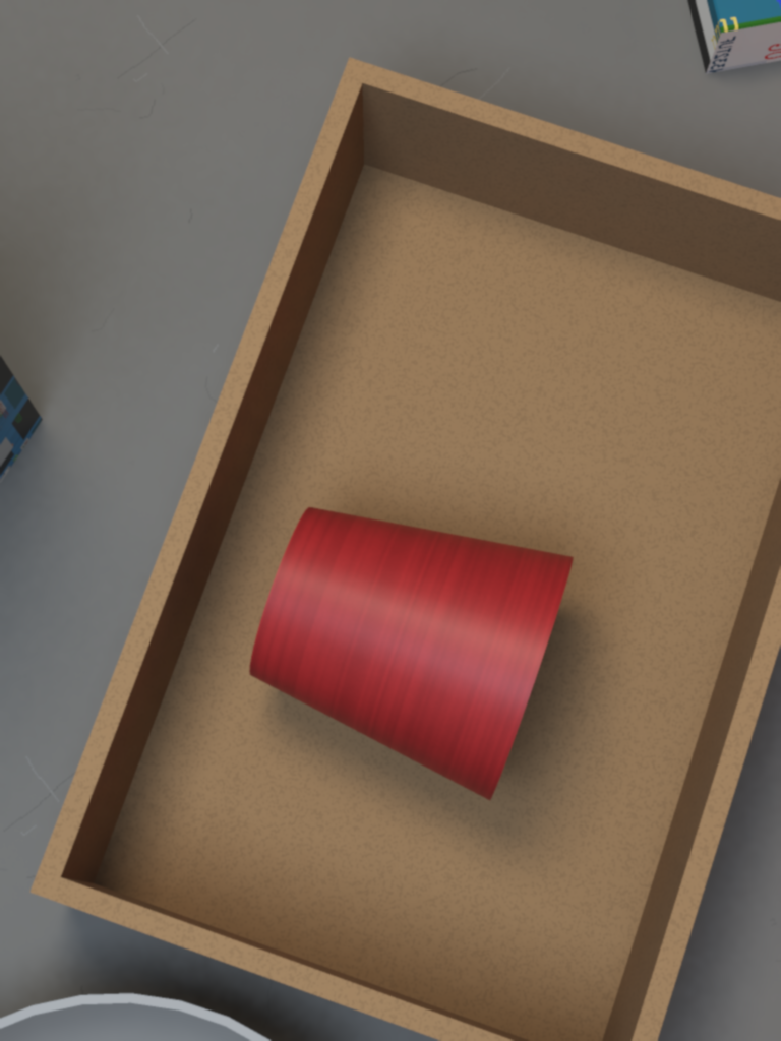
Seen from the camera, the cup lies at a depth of 0.621 meters.
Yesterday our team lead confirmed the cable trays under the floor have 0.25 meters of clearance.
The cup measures 0.09 meters across.
